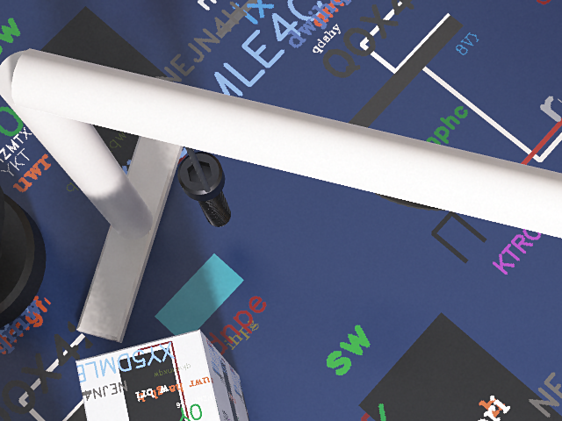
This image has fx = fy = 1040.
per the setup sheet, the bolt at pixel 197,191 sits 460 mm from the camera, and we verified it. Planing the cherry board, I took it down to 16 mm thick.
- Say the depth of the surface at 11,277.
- 546 mm
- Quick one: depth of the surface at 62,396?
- 556 mm
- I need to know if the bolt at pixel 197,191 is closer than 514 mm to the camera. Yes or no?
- yes
